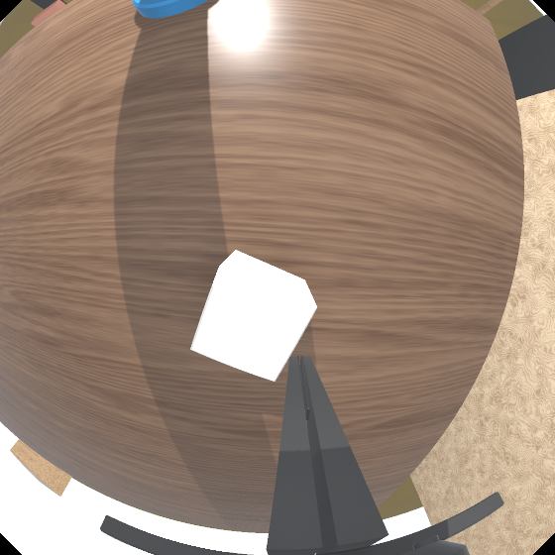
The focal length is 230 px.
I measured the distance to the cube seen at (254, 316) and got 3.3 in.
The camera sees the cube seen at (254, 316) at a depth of 3.3 in.
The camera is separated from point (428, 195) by 4.2 in.
